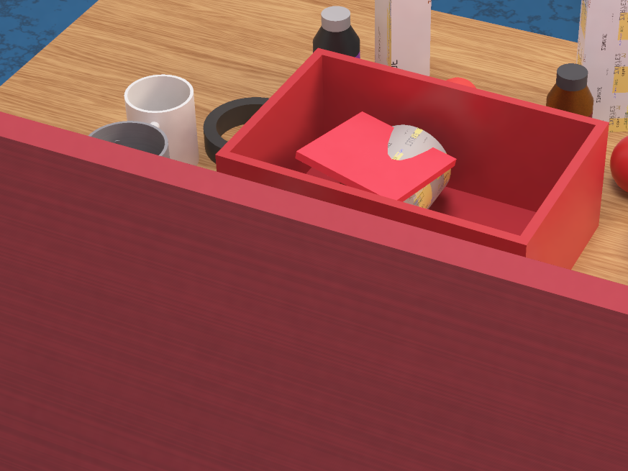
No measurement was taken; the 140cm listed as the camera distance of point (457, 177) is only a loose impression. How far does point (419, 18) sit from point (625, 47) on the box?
20.7cm
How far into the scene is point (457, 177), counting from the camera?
164.1cm
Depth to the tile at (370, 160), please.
154.8cm
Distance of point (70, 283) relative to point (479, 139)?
72cm
